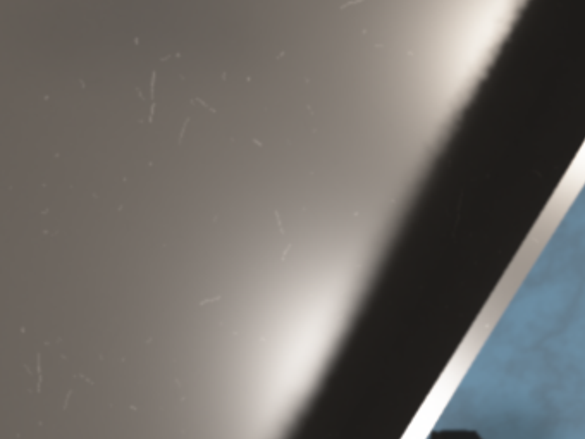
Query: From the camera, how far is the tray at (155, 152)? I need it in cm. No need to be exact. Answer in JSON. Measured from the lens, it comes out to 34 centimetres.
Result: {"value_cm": 34}
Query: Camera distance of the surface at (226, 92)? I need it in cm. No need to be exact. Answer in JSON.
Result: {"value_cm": 34}
